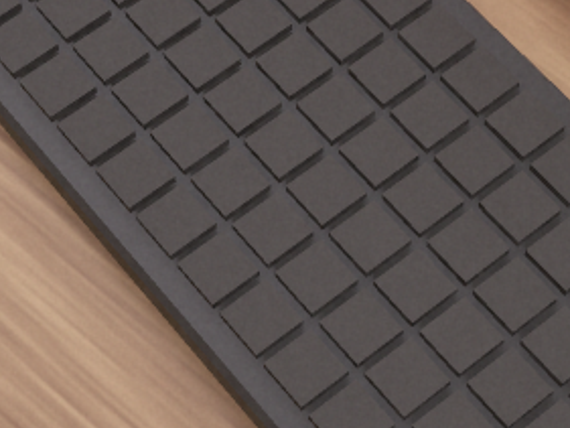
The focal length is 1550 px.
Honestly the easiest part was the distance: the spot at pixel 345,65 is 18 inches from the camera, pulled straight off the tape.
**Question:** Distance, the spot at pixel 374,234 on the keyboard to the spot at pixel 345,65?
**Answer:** About 2.3 inches.

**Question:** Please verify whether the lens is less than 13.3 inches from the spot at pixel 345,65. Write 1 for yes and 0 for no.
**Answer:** 0

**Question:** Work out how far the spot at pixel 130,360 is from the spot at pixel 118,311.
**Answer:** About 0.6 inches.

